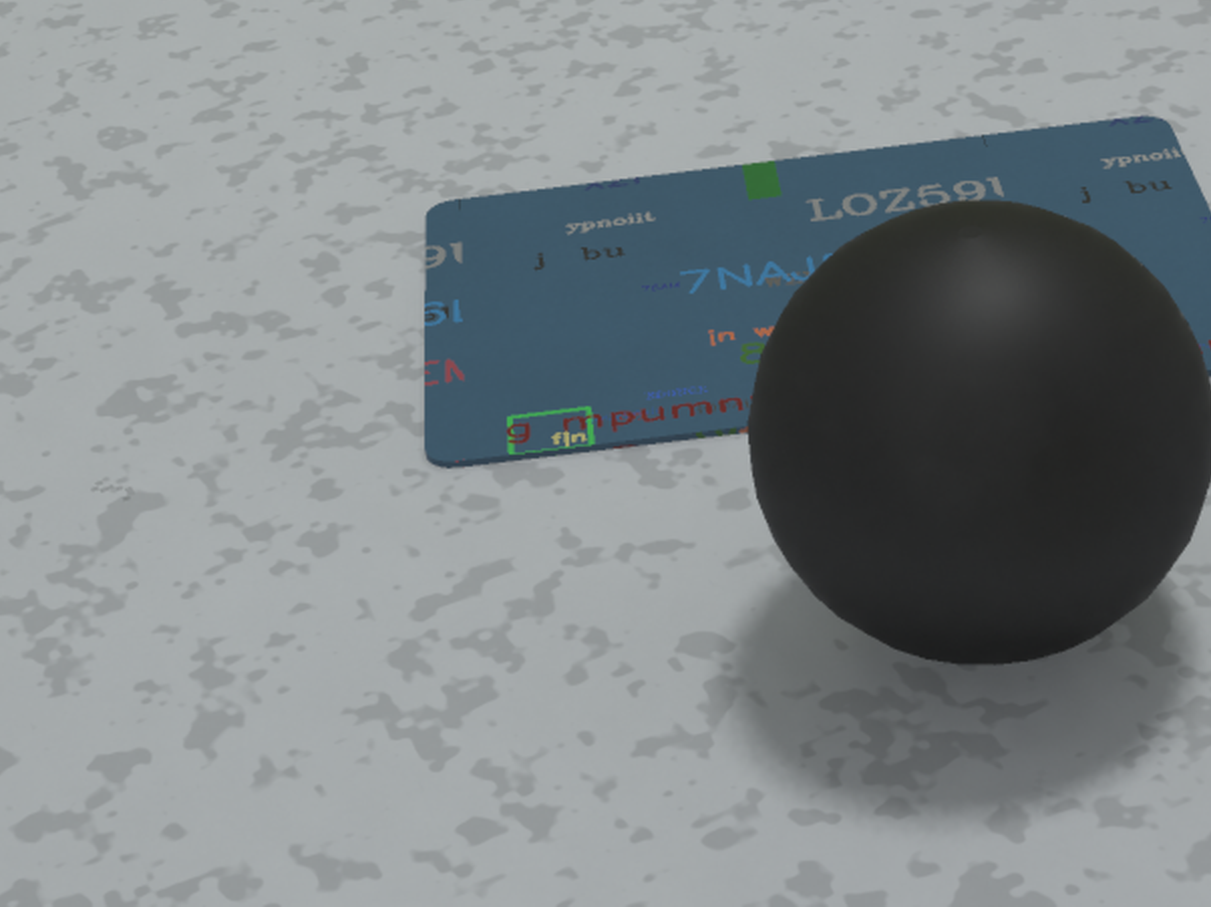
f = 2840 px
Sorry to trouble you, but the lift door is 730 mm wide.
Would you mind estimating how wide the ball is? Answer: Approximately 38 mm.
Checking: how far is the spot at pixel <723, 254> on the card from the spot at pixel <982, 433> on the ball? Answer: Approximately 91 mm.
